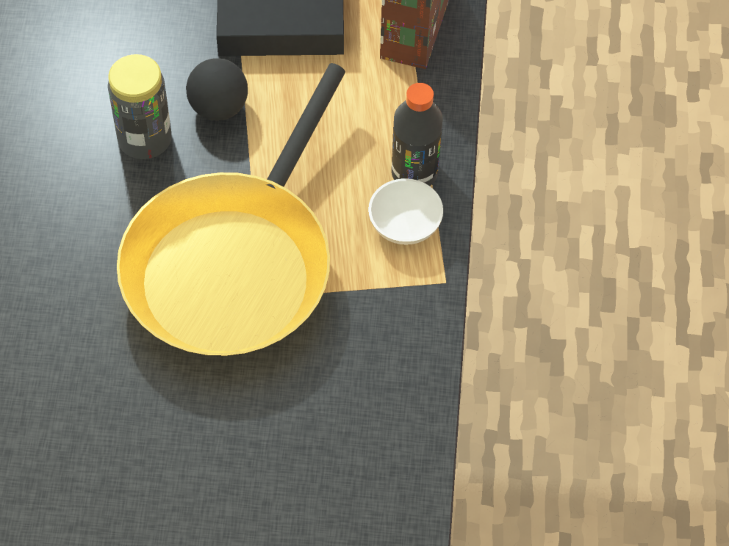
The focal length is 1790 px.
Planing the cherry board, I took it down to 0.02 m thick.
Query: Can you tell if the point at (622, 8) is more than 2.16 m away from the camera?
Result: yes
